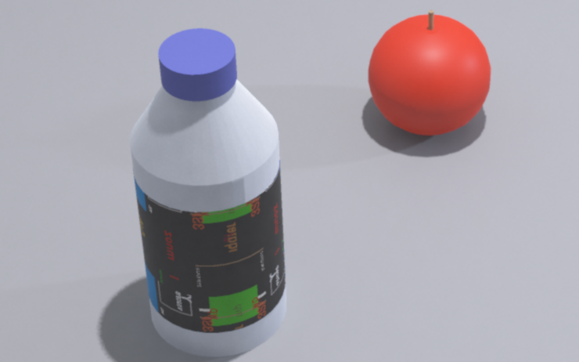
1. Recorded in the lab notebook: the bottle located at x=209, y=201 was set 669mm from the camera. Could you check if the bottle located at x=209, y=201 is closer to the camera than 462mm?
nope
